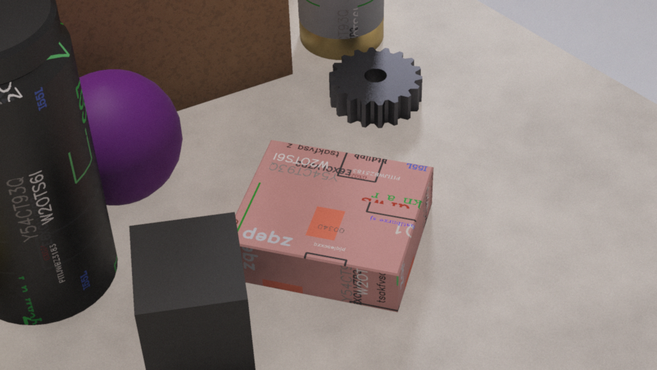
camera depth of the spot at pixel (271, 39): 26 inches
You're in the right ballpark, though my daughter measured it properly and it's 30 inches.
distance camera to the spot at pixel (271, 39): 30 inches
